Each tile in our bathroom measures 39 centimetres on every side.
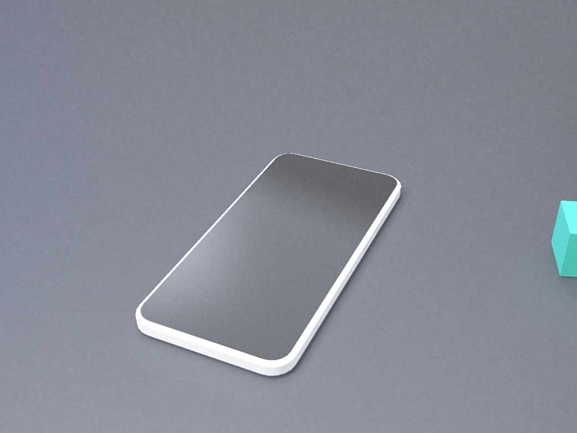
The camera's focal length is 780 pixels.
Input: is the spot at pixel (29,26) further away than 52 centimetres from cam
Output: Yes
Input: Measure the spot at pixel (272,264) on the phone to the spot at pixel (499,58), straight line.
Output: Roughly 30.1 centimetres
